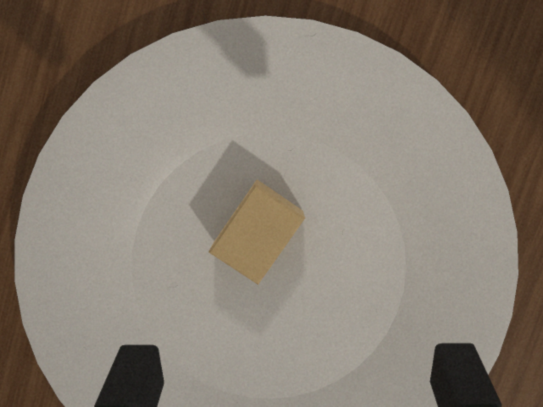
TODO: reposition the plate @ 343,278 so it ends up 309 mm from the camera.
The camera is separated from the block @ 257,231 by 209 mm.
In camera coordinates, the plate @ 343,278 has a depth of 234 mm.
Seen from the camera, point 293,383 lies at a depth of 242 mm.
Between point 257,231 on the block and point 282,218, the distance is 12 mm.
